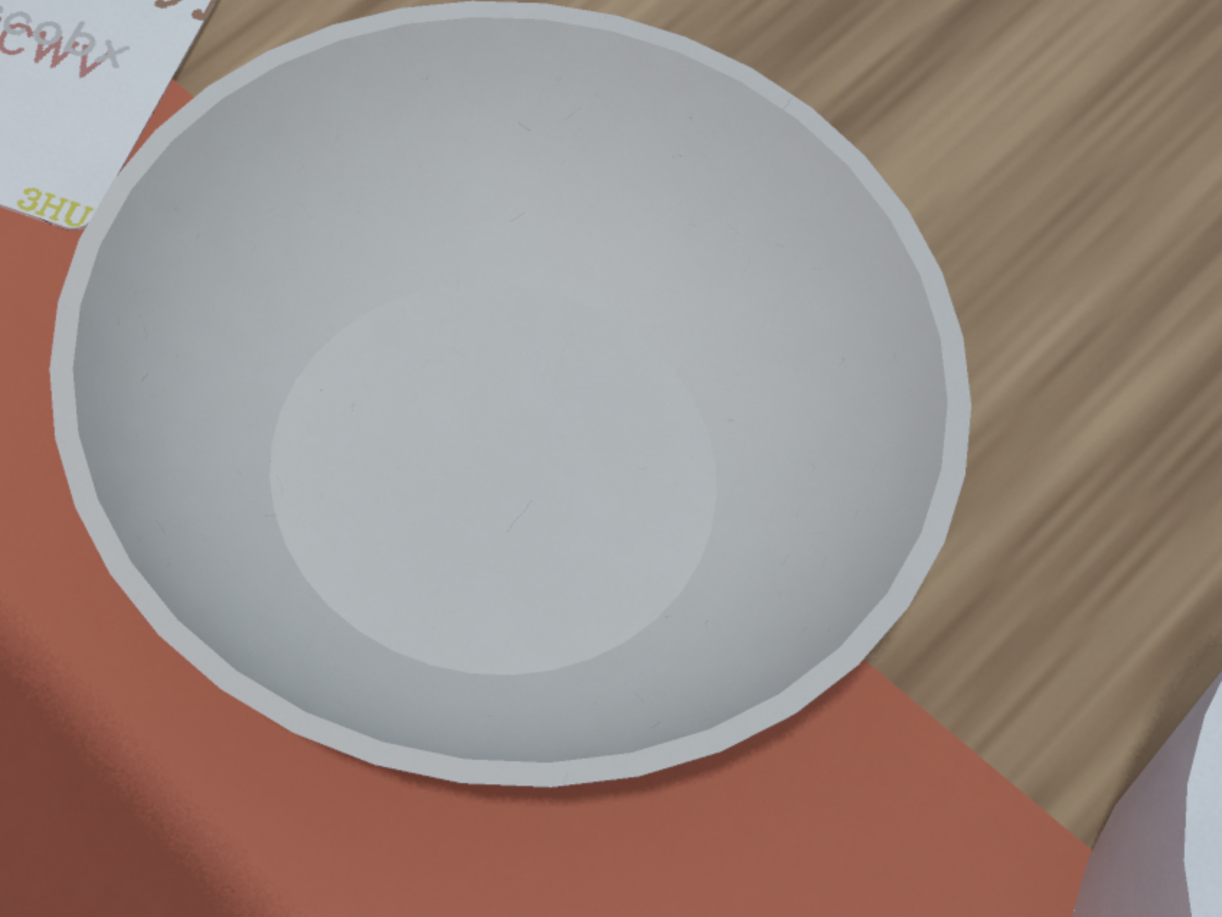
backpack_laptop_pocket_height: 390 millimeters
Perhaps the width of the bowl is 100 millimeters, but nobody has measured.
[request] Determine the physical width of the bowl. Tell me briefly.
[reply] Just about 119 millimeters.
